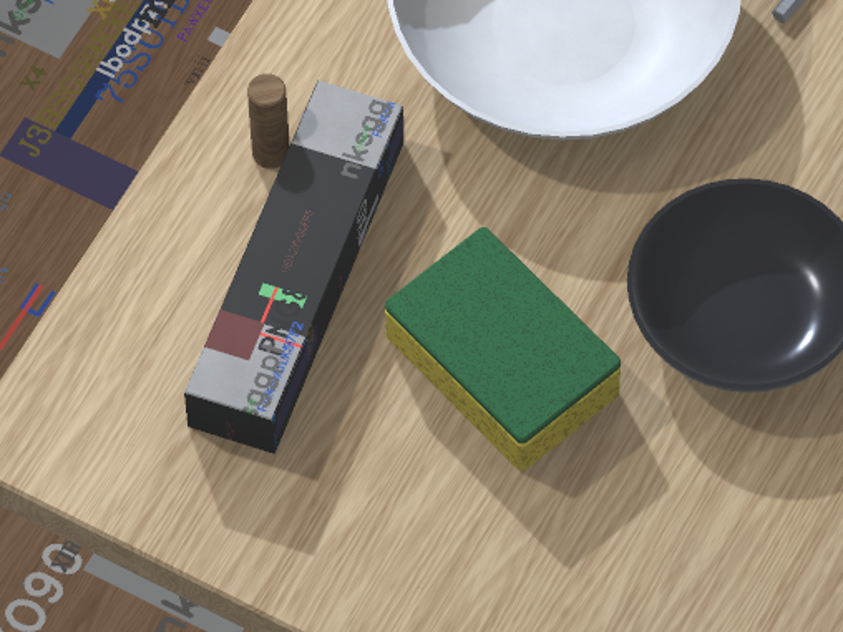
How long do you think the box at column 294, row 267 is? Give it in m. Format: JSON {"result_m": 0.2}
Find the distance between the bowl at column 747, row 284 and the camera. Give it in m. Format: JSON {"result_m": 2.94}
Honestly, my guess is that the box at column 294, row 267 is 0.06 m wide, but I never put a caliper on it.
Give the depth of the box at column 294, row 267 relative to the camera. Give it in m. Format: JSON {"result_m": 2.9}
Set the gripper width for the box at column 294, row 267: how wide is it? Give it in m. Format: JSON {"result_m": 0.05}
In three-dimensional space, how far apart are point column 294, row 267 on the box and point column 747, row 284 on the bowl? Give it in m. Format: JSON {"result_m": 0.24}
